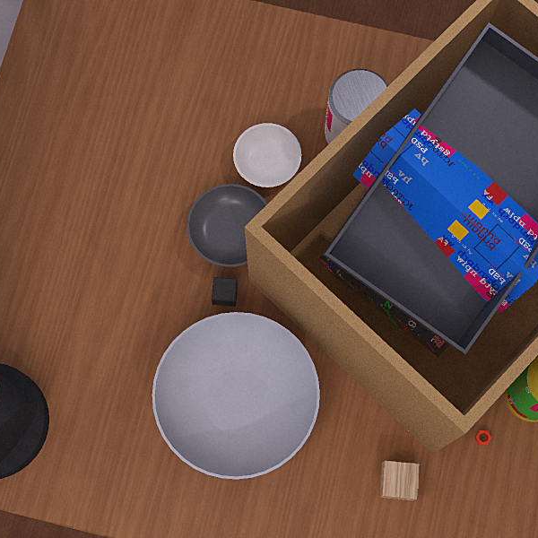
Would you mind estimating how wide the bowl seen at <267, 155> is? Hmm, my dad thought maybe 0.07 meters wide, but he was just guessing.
0.08 meters
